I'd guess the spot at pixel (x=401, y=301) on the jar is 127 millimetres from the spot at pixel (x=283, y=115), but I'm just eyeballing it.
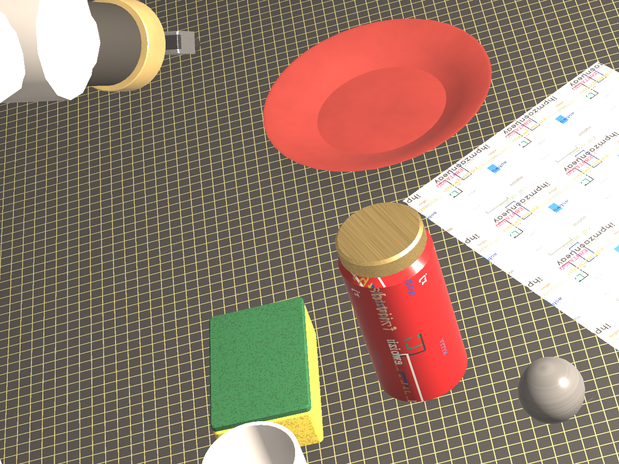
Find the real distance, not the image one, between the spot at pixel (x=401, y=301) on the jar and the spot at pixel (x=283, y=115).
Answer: 365 millimetres
